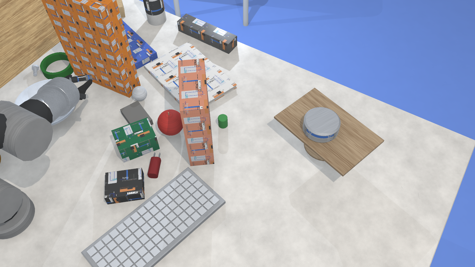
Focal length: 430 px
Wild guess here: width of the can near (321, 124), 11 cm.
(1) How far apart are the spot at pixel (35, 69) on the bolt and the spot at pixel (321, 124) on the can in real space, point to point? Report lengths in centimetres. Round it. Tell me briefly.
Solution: I'd say 83 cm.
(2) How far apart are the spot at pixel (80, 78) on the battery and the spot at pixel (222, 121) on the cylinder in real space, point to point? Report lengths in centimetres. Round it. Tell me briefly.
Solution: Close to 35 cm.
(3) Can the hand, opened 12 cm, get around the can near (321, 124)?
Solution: yes
